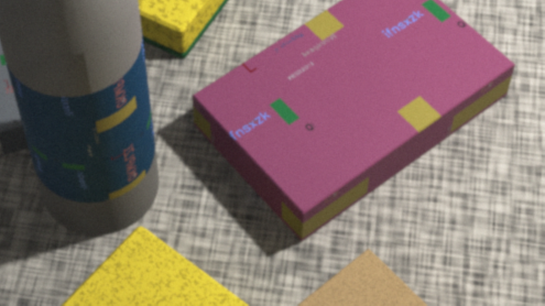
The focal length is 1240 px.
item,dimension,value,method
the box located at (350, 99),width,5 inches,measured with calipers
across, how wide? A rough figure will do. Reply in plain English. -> I'll go with the given 5 inches.
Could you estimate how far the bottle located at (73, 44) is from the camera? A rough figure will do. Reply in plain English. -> The camera is 27 inches from the bottle located at (73, 44).
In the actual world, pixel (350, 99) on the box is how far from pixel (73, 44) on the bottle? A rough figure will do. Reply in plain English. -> 10 inches
